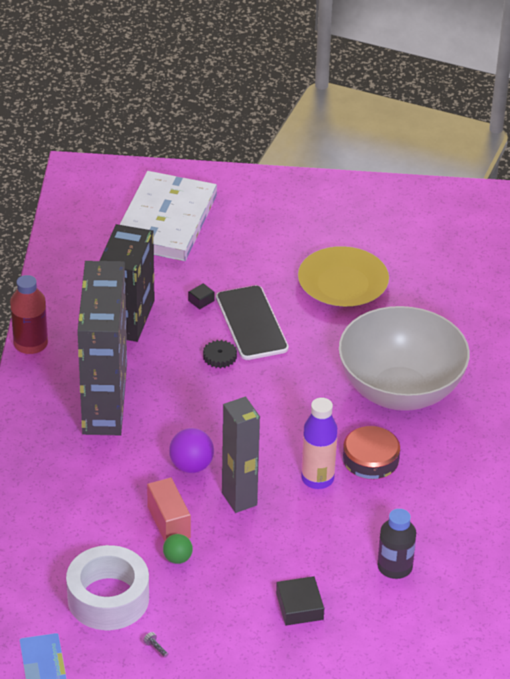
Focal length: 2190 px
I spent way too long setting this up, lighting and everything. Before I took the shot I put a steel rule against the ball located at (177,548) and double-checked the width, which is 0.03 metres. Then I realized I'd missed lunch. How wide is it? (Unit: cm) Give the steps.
Actual size = 3.0 cm (as stated)
So the width is 3.0 cm.
